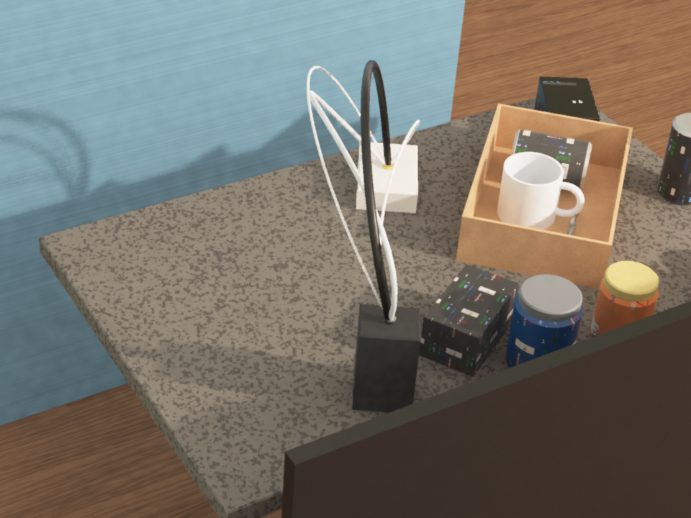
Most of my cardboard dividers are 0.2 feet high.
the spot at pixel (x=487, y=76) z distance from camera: 12.1 feet
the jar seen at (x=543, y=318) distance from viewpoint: 5.8 feet
